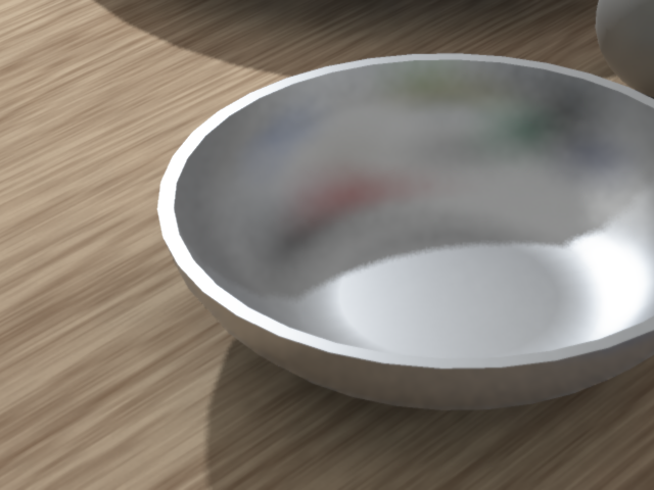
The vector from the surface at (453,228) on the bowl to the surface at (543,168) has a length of 26 mm.
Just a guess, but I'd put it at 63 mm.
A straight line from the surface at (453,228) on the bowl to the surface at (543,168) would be 26 mm long.
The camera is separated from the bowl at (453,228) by 423 mm.
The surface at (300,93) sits 428 mm from the camera.
